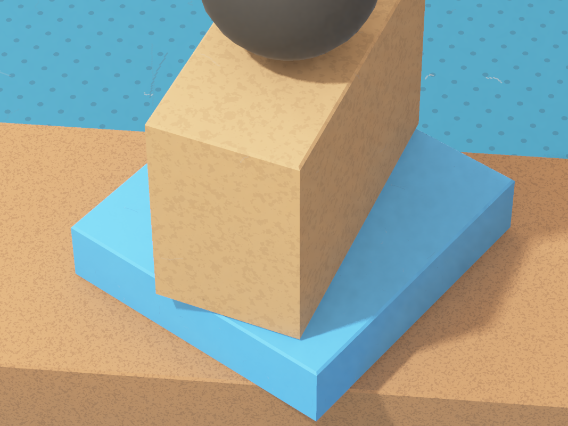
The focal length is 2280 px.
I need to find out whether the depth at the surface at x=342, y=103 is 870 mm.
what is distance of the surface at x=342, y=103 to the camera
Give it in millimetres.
683
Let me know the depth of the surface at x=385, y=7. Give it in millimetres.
709
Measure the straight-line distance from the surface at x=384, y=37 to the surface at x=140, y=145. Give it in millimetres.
135
